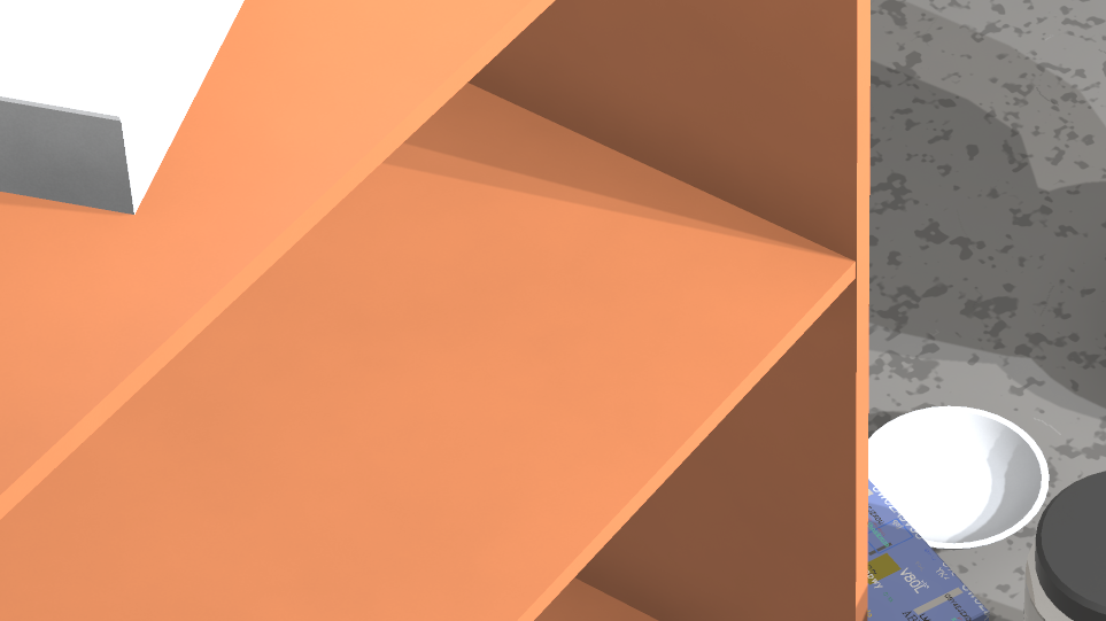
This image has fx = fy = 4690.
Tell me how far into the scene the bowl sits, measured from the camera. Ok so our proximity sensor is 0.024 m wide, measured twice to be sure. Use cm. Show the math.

Actual size ~ 6.2 cm
Edge pixels: (905, 519), (1011, 422)
Apparent size = sqrt((1011 - 905)**2 + (519 - 422)**2) = 144 px
Distance from the camera = focal length * actual size / apparent size = 4690 * 6.2 / 144 = 201.9 cm
